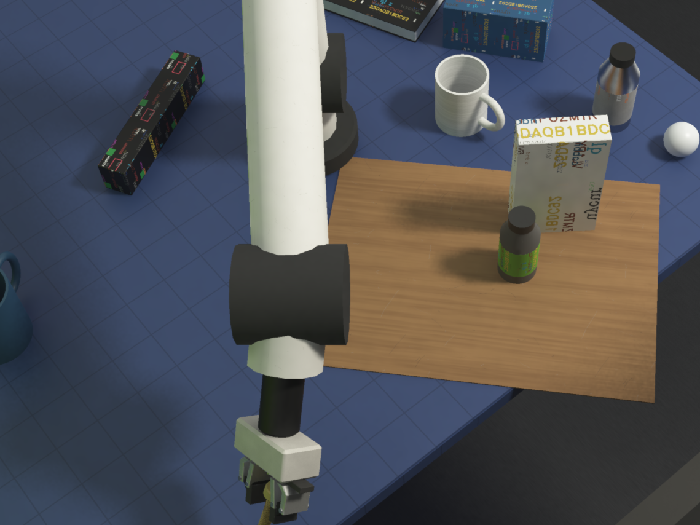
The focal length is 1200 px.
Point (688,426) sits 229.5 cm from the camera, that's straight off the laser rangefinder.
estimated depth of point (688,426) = 229.5 cm.
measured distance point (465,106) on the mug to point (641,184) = 23.5 cm.
